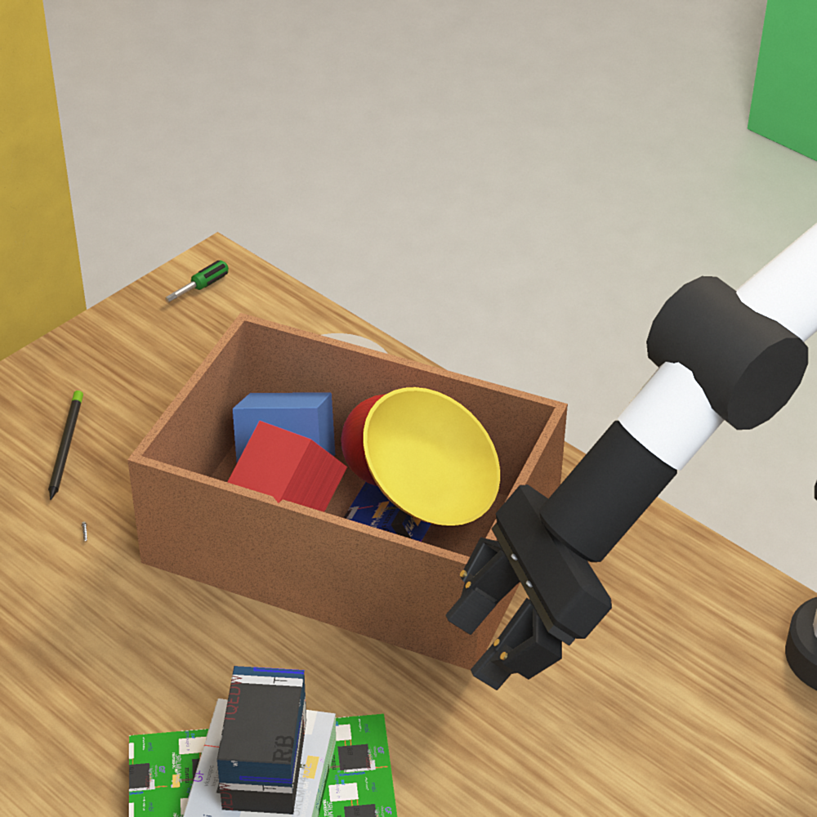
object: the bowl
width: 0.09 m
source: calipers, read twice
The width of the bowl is 0.09 m.
